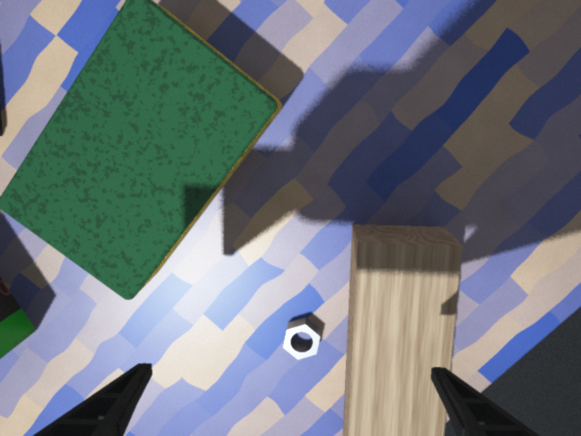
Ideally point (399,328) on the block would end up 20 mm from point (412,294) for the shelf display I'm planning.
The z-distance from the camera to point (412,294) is 197 mm.
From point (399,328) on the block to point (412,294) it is 15 mm.
